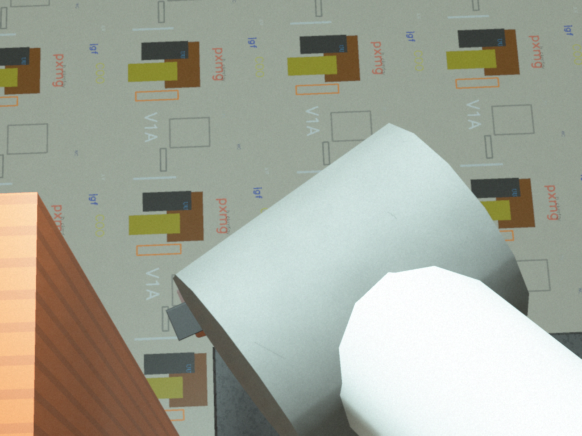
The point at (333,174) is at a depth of 0.49 meters.
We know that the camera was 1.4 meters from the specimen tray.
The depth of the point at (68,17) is 1.93 meters.
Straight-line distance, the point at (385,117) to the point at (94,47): 0.43 meters.
